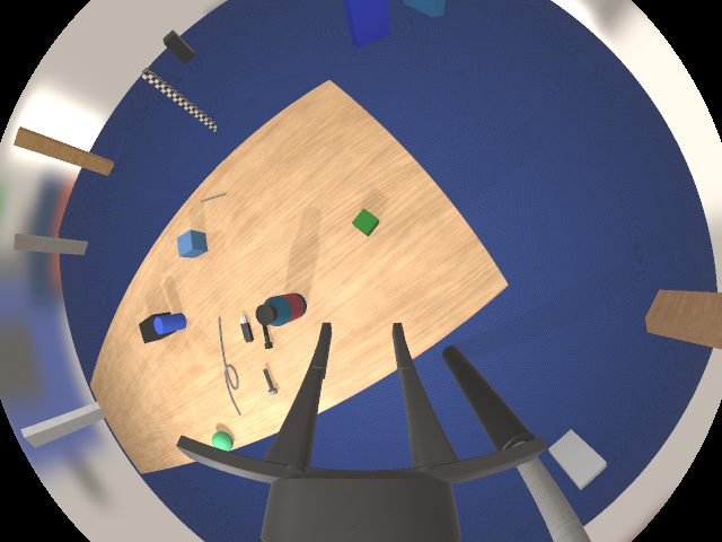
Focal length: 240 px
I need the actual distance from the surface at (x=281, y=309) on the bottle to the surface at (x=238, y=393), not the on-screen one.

That's roughly 11.4 in.

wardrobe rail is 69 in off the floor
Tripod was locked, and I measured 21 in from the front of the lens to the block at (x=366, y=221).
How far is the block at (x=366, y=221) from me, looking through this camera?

From what you told me, 21 in.

